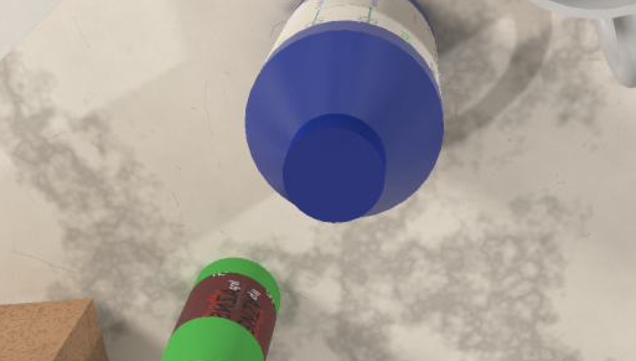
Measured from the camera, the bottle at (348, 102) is 0.28 metres away.
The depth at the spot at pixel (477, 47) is 0.391 metres.
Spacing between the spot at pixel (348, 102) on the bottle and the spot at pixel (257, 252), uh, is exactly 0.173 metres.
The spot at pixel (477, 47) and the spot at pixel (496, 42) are 0.008 metres apart.
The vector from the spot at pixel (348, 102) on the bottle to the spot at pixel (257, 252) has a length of 0.173 metres.
